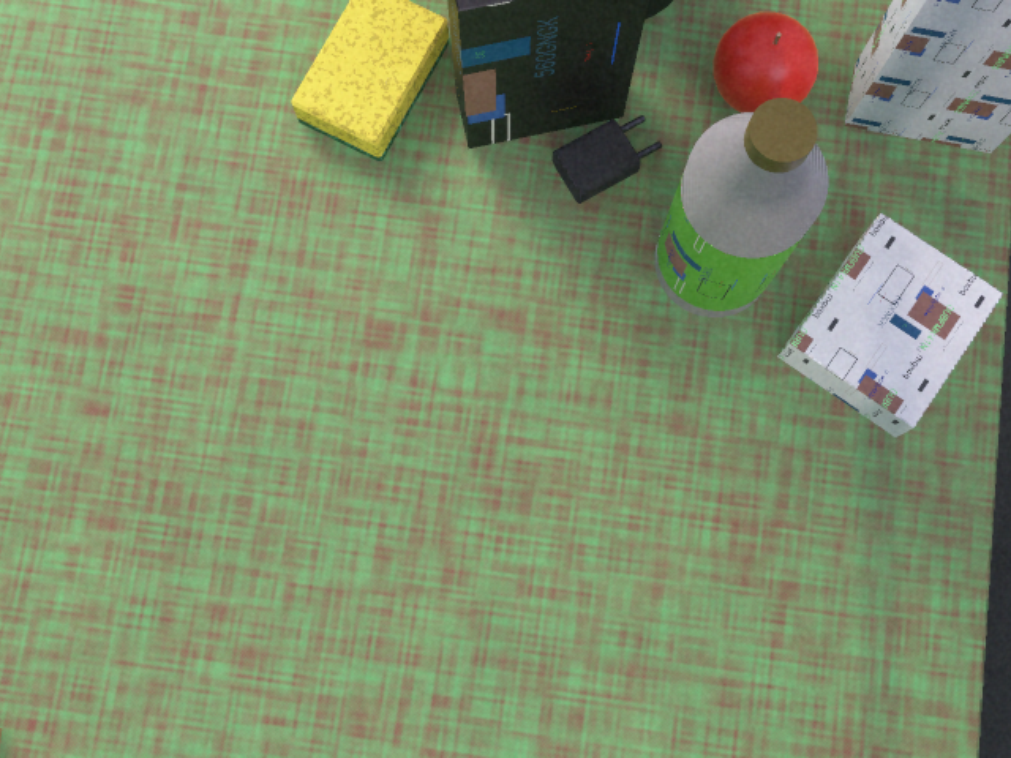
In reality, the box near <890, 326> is 82 millimetres wide.
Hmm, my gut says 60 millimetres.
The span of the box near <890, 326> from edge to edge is 82 millimetres.
